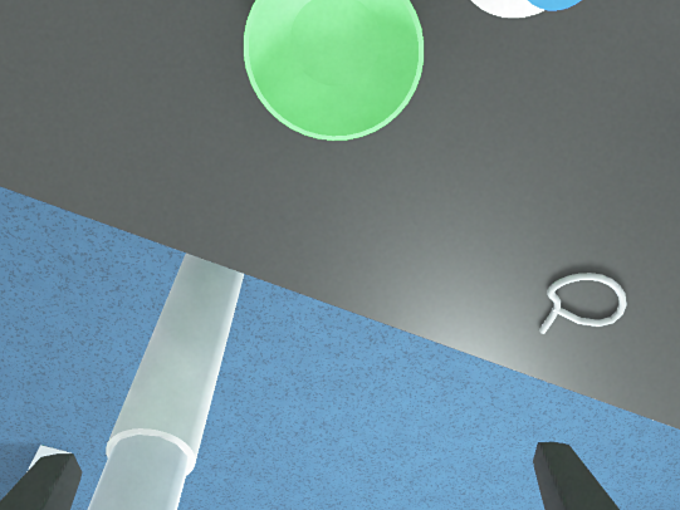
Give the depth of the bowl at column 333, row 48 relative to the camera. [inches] 14.9 inches
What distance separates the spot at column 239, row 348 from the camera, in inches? 59.6 inches
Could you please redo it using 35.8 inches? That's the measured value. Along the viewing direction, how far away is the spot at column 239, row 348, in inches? 35.8 inches
